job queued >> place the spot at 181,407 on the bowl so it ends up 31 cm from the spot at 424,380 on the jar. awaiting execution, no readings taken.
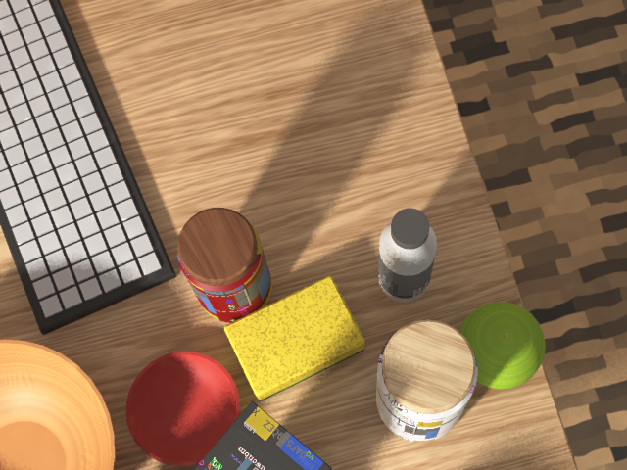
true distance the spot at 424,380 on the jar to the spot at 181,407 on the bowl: 25.2 cm
